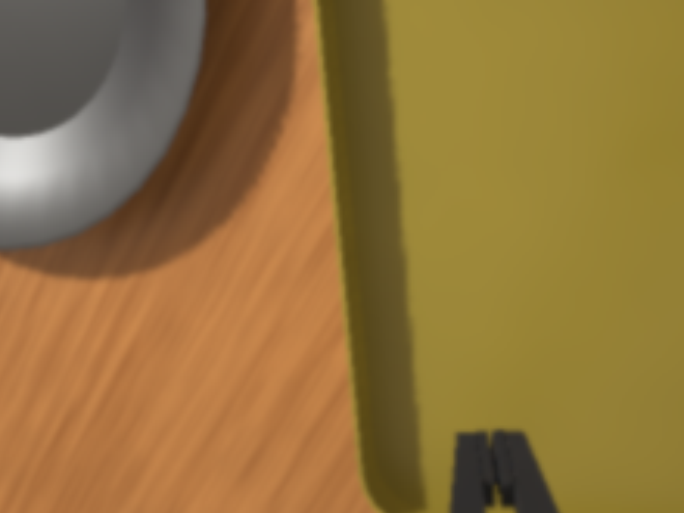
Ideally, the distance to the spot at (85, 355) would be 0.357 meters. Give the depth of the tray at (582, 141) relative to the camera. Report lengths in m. about 0.331 m
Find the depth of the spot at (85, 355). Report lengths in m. about 0.446 m
